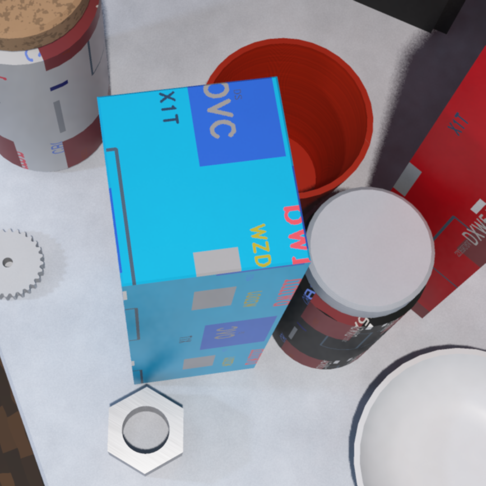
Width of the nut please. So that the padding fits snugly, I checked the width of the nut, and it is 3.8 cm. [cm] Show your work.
Actual size = 3.8 cm (your figure)
No estimate is needed, so the answer is 3.8 cm.
